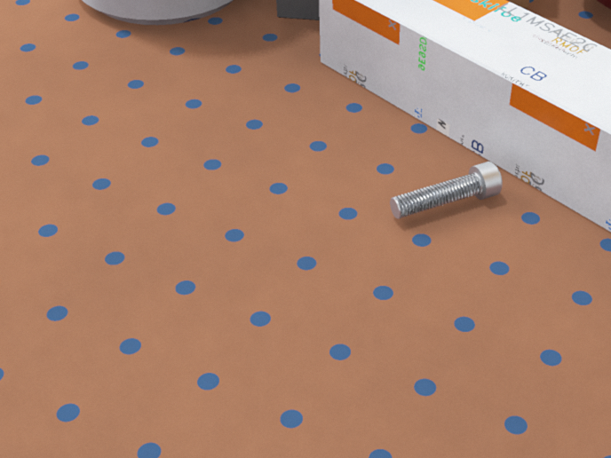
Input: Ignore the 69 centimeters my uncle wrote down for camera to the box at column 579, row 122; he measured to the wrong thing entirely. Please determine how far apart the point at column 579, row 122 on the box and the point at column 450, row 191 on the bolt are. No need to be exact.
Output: 5 centimeters.
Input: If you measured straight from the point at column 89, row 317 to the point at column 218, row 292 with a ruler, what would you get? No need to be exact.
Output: 4 centimeters.
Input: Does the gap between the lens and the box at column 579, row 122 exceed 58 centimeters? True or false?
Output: False.
